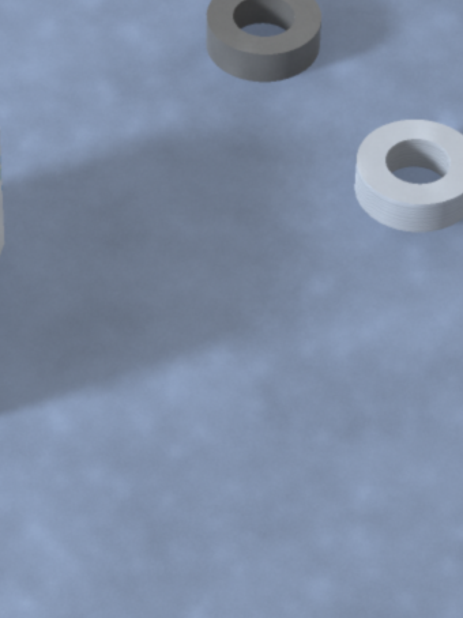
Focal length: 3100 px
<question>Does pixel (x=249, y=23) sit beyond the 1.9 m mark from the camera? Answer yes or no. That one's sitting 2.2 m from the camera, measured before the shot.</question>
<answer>Yes.</answer>
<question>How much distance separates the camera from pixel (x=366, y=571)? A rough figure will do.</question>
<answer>1.9 m.</answer>
